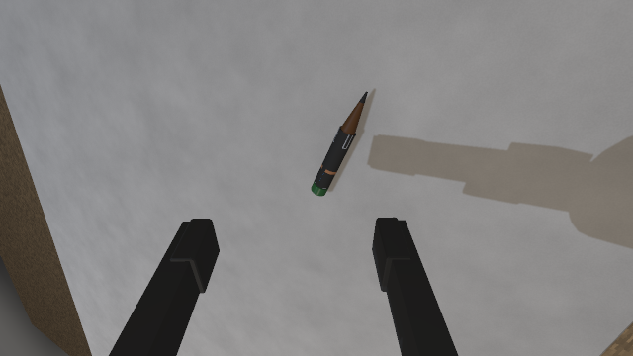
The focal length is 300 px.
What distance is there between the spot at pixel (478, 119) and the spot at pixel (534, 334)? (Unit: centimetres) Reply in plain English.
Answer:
Between the spot at pixel (478, 119) and the spot at pixel (534, 334), the distance is 15.8 centimeters.
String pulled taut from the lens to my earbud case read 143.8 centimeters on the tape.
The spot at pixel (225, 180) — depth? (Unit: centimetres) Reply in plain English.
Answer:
In camera coordinates, the spot at pixel (225, 180) has a depth of 28.6 centimeters.
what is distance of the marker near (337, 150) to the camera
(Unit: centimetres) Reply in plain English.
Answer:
The marker near (337, 150) sits 20.7 centimeters from the camera.
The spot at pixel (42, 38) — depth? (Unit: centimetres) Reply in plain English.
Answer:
The depth of the spot at pixel (42, 38) is 33.1 centimeters.
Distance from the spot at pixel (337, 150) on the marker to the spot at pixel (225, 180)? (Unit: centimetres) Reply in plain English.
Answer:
The straight-line distance between the spot at pixel (337, 150) on the marker and the spot at pixel (225, 180) is 13.2 centimeters.
